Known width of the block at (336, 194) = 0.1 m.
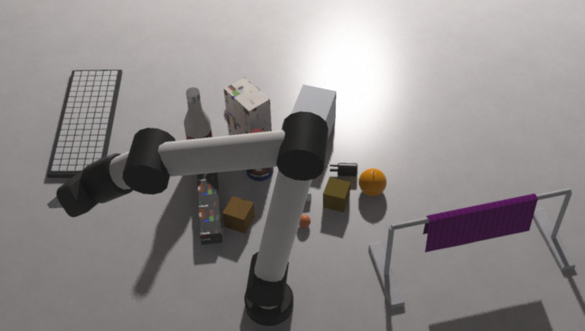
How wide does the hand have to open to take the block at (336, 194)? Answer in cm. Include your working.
Real size = 10.0 cm (given)
So the width is 10.0 cm.
